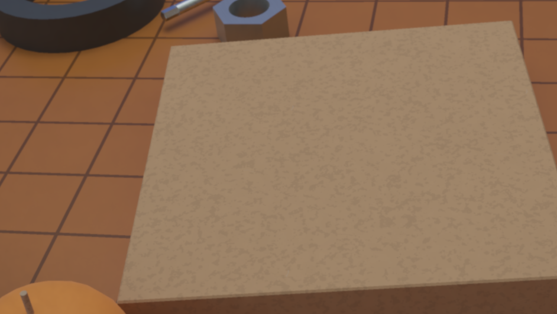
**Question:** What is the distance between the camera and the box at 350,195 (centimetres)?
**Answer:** 43.4

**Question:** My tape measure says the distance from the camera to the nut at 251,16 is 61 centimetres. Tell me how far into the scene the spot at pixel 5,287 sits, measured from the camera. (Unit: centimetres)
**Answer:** 45.8

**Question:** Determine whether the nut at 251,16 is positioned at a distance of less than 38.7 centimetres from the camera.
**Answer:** No.

